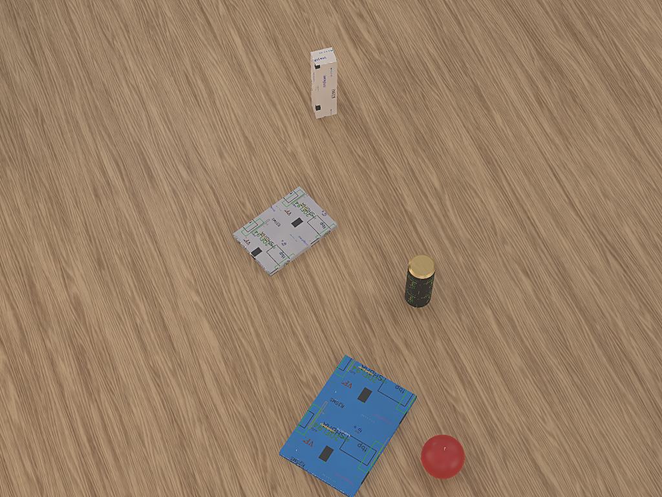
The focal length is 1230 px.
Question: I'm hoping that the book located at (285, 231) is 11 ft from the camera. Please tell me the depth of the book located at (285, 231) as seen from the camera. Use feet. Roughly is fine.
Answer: I'd estimate 8 ft.

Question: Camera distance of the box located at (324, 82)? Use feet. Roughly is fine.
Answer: 8 ft, roughly.

